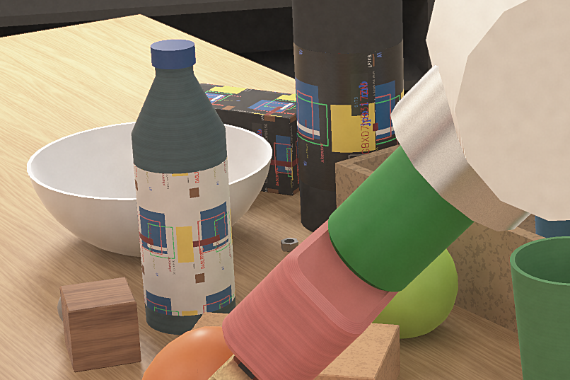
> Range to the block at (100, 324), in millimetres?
About 1046 millimeters from the camera.
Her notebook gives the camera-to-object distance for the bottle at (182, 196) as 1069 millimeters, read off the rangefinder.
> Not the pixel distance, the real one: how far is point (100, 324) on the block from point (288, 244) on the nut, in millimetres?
Straight line: 230 millimeters.
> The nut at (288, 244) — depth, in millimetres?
Depth: 1244 millimeters.
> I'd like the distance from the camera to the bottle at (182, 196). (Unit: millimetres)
That's given as 1069 millimeters.
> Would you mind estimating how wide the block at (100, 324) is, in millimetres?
49 millimeters wide.
